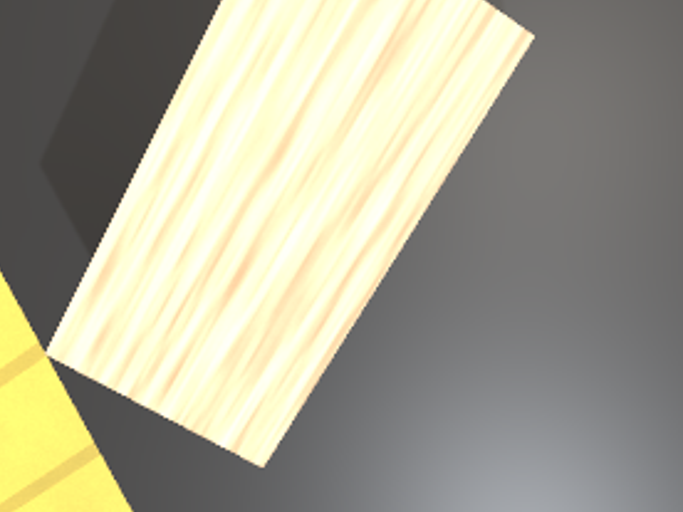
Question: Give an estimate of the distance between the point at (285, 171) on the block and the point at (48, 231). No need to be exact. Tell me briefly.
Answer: Straight-line distance, the point at (285, 171) on the block to the point at (48, 231): 7 cm.

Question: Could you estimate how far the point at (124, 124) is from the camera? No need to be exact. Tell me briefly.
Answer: Seen from the camera, the point at (124, 124) lies at a depth of 18 cm.

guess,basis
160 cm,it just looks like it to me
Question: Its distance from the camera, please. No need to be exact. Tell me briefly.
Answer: The distance from the camera to the point at (124, 124) is 18 cm.

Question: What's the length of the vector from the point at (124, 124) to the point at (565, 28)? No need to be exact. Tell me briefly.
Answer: The straight-line distance between the point at (124, 124) and the point at (565, 28) is 9 cm.

